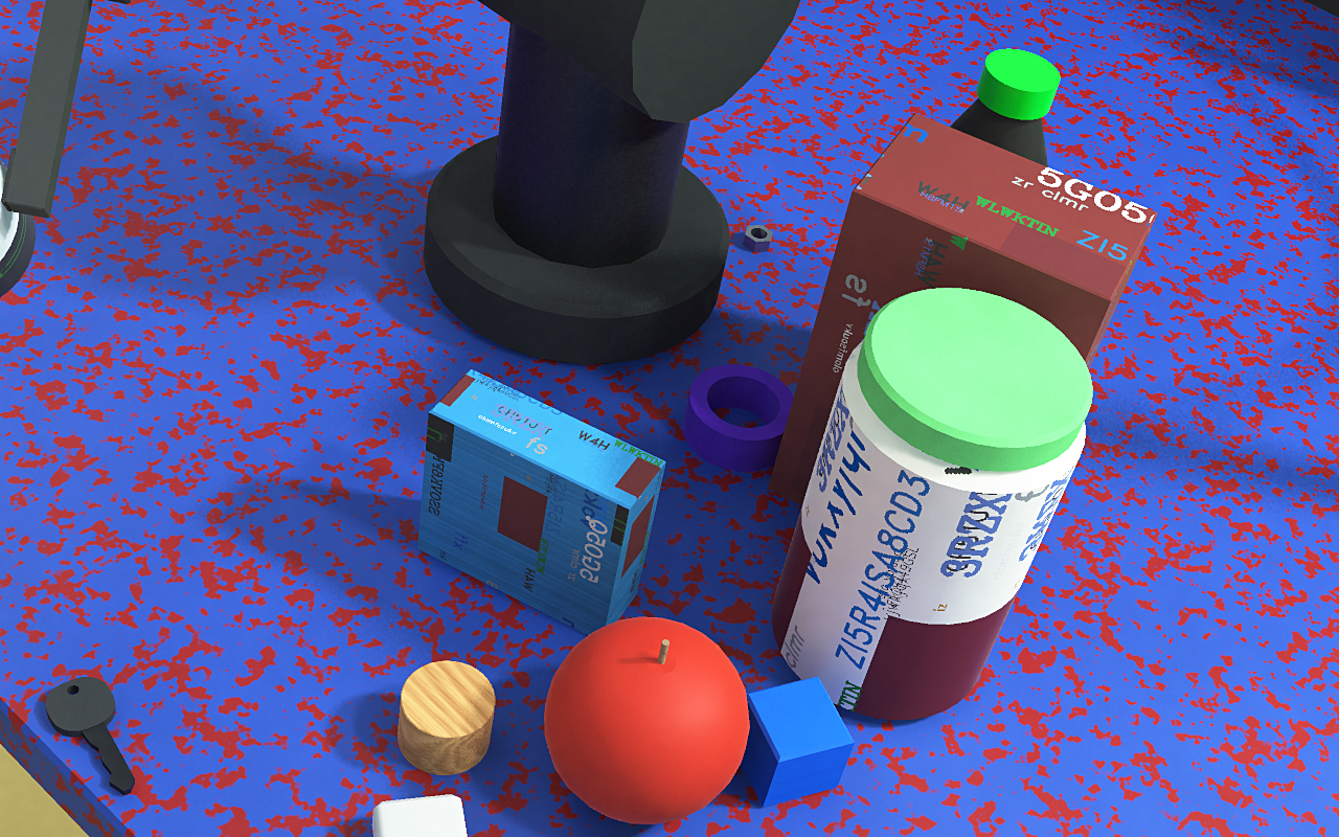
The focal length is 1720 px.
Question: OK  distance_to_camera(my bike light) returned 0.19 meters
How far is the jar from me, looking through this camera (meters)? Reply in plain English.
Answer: Somewhere near 0.568 meters.

